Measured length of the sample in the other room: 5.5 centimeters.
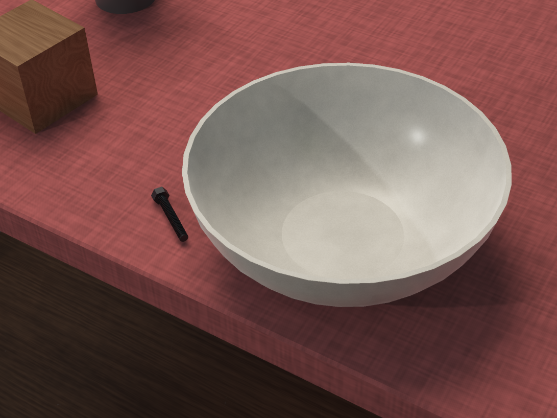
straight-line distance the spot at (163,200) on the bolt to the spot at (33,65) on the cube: 13.1 centimeters
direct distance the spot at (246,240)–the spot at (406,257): 9.5 centimeters
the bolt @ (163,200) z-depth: 58.9 centimeters
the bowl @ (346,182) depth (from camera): 59.9 centimeters
